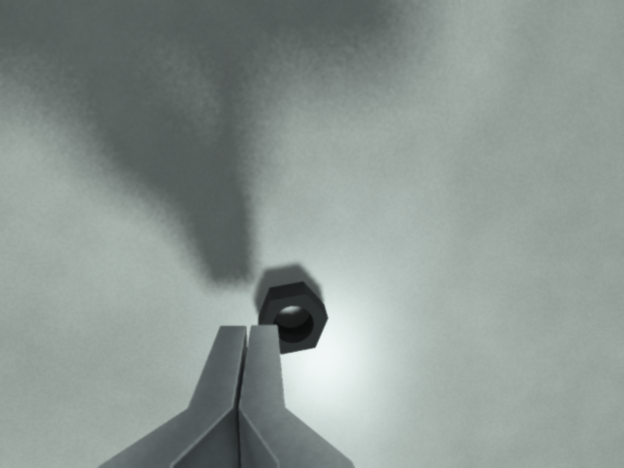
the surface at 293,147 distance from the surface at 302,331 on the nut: 4.9cm
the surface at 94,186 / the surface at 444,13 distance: 9.4cm
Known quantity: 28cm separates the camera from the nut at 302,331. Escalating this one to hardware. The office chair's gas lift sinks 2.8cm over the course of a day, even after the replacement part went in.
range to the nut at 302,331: 28cm
